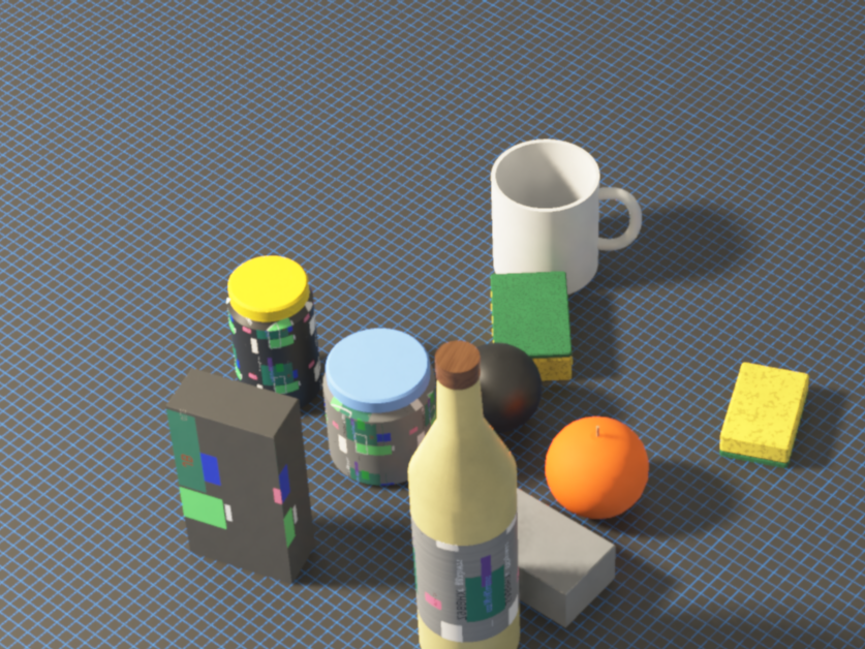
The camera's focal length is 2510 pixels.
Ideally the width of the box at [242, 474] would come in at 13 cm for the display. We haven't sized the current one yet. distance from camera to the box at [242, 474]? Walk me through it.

True span ≈ 9.8 cm
Endpoints: (179, 482), (305, 468)
Span in the image = sqrt((305 - 179)^2 + (482 - 468)^2) = 127 px
Distance = focal length * true span / span in the image = 2510 * 9.8 / 127 = 193.7 cm
